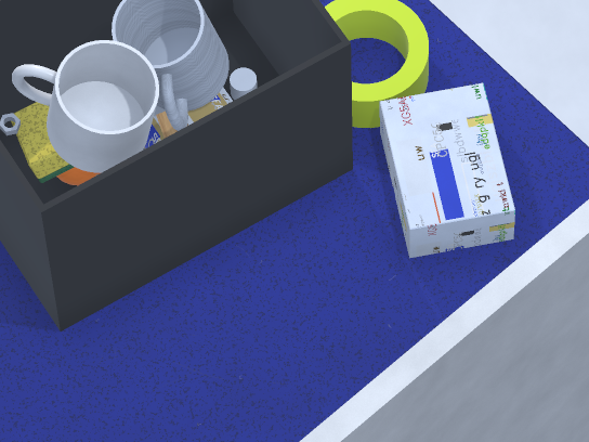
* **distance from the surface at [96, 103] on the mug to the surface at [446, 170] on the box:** 1 foot.
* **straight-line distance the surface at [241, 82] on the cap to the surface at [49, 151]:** 0.8 feet.
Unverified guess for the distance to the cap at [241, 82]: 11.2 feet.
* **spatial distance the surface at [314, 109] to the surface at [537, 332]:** 1.5 feet.
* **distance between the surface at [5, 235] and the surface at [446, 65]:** 1.4 feet.
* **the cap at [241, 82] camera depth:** 11.5 feet.
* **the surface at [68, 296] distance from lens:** 11.1 feet.
